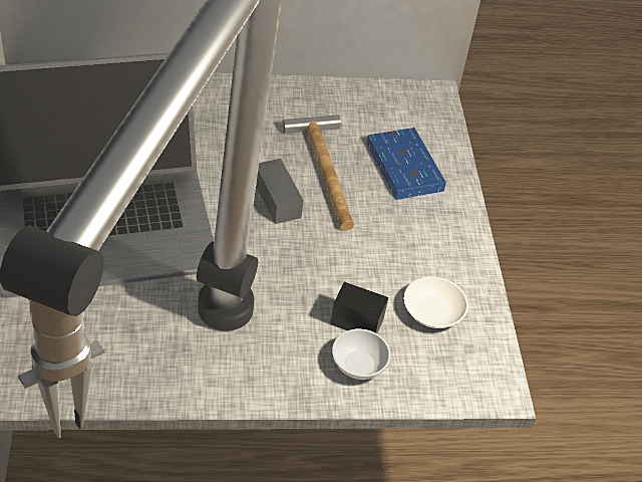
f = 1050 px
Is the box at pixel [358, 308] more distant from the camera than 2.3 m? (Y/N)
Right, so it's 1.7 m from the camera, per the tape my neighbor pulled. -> N
